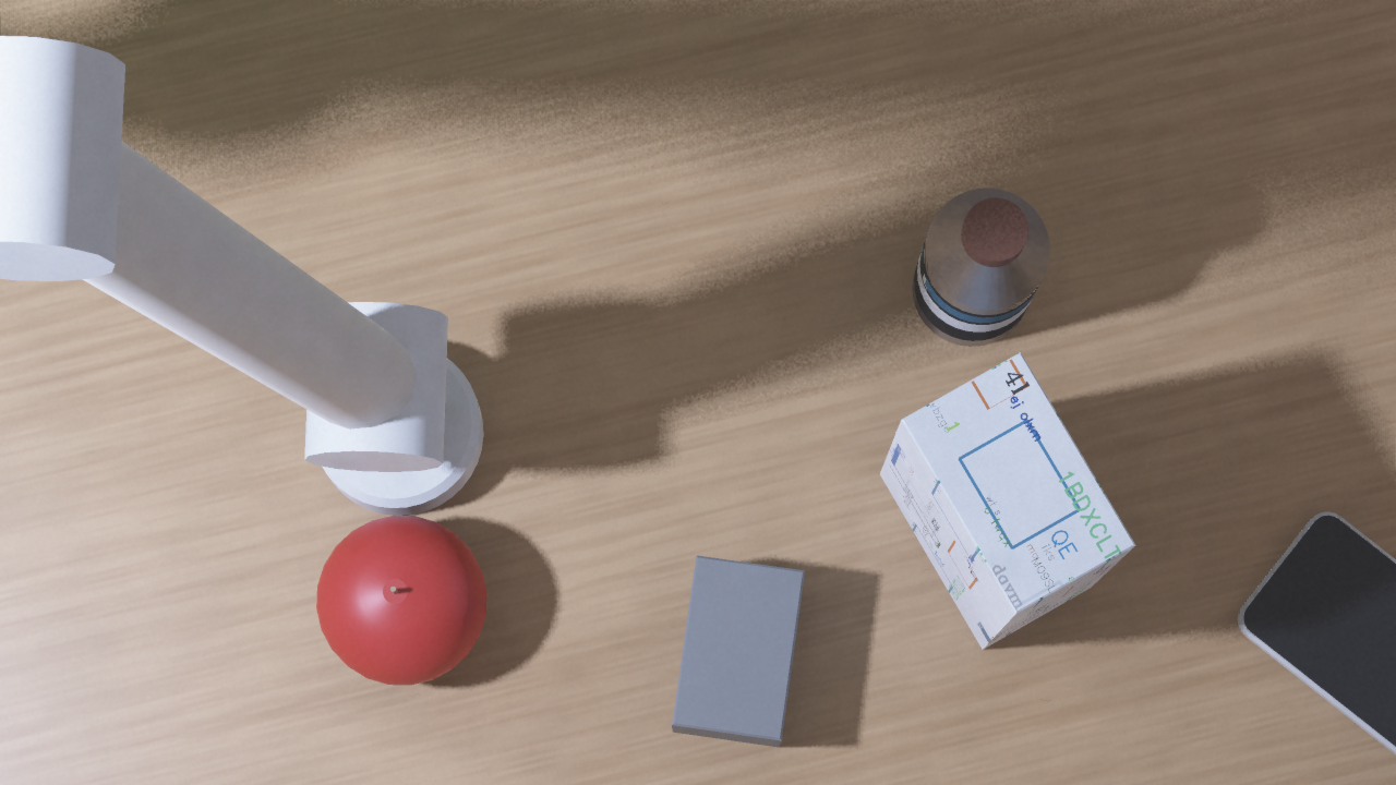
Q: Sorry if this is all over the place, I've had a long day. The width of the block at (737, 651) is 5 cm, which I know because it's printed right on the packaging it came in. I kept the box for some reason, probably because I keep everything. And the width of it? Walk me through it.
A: Actual size ≈ 5.0 cm, as given
Answer: 5.0 cm
